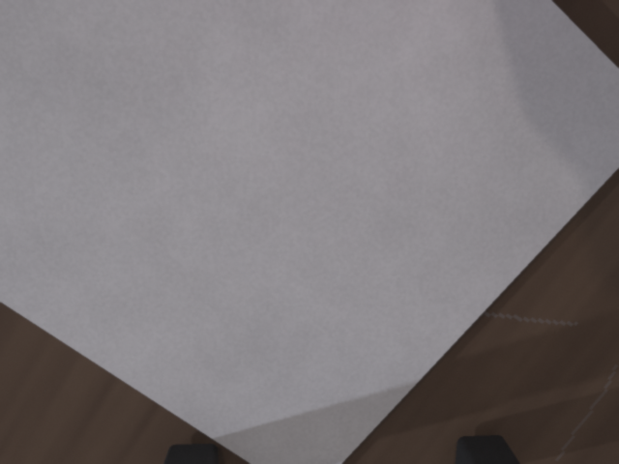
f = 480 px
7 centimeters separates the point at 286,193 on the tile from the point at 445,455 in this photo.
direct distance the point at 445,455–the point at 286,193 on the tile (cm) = 7
